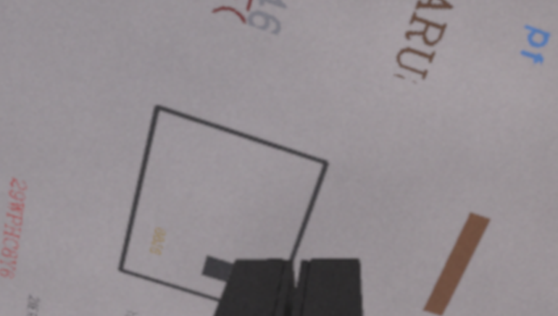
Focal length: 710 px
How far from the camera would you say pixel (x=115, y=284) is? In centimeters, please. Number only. 15.8
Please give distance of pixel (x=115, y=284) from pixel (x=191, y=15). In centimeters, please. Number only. 6.3
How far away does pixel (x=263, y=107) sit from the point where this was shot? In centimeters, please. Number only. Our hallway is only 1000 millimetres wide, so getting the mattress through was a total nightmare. 13
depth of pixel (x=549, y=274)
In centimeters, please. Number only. 13.6
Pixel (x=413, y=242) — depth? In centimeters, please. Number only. 13.8
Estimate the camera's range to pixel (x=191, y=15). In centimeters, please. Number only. 12.4
